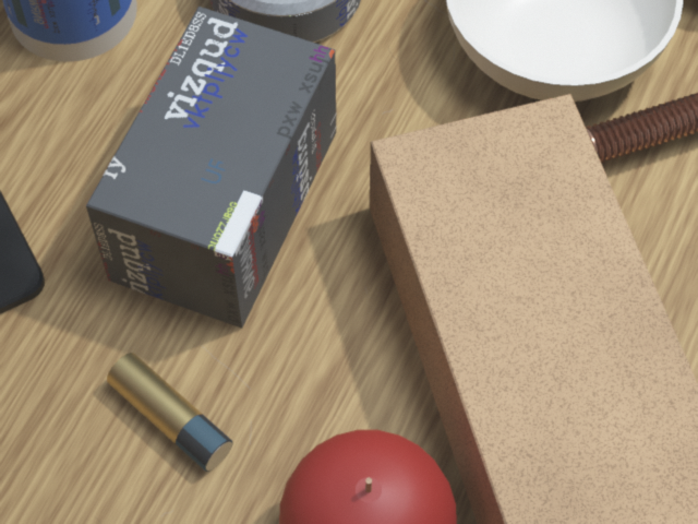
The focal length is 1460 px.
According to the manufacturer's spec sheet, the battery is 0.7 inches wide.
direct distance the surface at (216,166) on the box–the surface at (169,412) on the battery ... 4.5 inches
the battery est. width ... 0.7 inches
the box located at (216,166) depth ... 26.3 inches
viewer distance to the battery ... 26.3 inches
